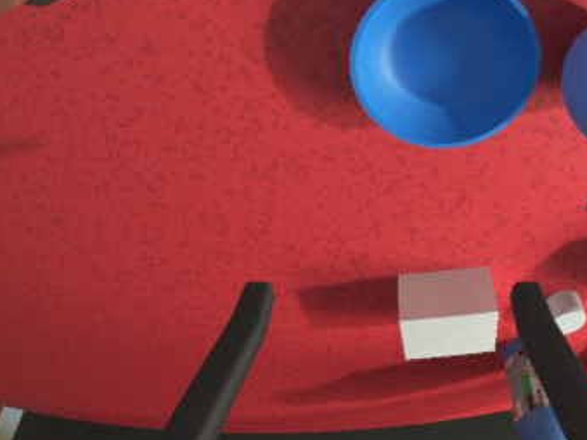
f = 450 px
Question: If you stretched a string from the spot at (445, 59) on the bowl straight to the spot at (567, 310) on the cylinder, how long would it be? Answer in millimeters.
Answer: 231

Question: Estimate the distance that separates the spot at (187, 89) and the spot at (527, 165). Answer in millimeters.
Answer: 215

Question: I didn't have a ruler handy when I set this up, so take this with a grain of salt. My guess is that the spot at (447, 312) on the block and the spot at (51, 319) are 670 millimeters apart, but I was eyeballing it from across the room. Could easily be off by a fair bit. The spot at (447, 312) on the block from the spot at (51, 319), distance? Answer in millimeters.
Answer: 446

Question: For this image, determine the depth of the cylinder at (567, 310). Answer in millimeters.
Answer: 309

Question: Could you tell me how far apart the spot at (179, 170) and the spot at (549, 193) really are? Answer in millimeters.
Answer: 251

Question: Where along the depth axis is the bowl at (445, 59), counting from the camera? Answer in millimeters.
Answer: 216

